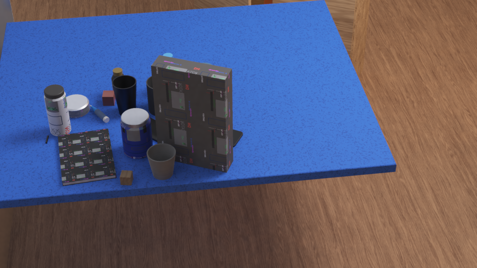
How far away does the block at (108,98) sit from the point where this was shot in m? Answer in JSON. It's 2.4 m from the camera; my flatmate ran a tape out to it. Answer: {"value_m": 2.4}
